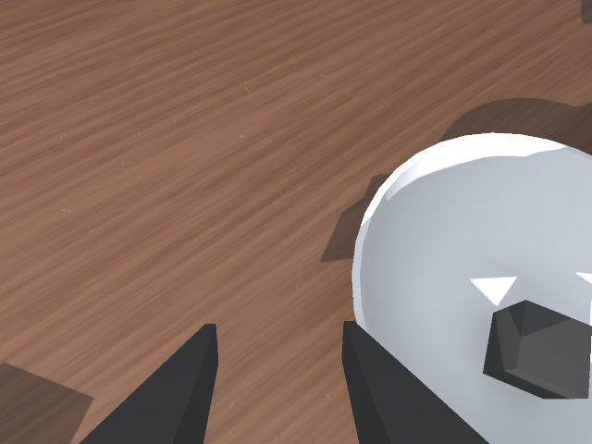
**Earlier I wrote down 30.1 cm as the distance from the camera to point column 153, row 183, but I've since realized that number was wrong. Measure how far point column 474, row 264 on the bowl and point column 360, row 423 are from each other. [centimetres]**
12.4

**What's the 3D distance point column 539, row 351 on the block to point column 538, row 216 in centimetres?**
7.5

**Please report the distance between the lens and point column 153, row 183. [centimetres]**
21.1

